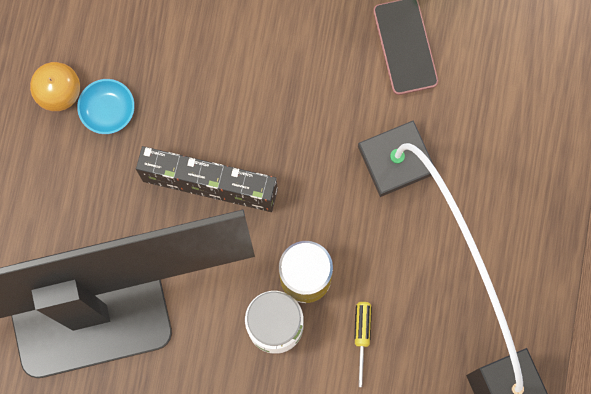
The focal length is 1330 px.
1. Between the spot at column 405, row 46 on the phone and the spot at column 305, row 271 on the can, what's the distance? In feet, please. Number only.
1.3
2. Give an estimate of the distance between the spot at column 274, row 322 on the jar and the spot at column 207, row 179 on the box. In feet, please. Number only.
0.7
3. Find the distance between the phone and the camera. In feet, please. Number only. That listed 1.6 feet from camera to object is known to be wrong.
6.5
